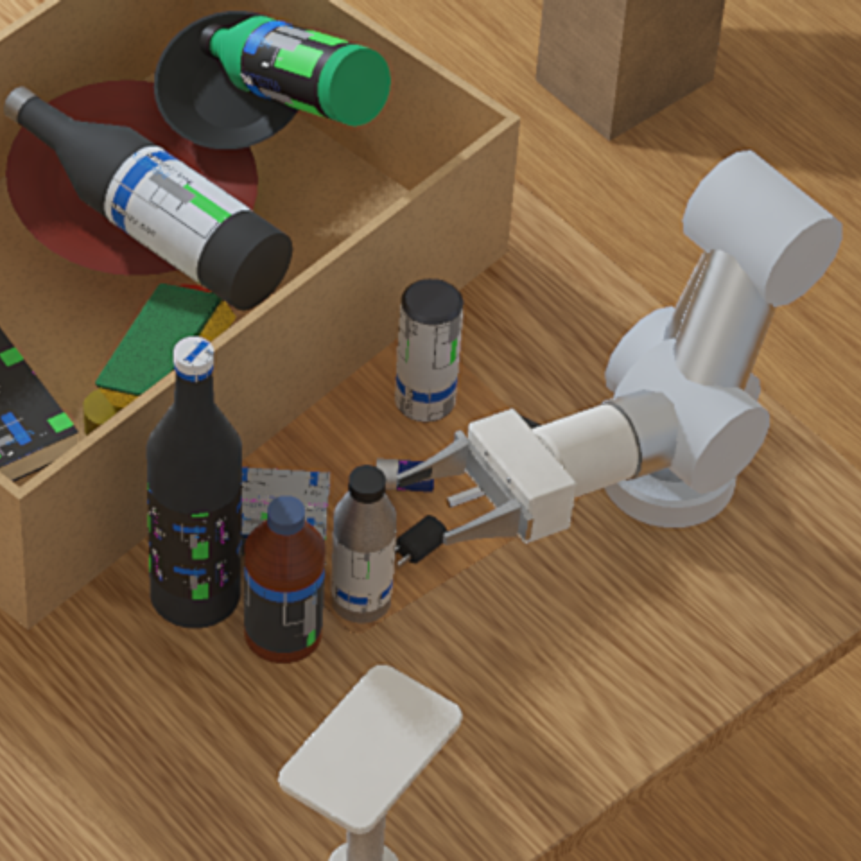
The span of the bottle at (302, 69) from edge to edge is 0.07 m.
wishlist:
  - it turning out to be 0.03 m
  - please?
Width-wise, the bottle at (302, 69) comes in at 0.07 m.
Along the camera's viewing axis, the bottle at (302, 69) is 2.96 m out.
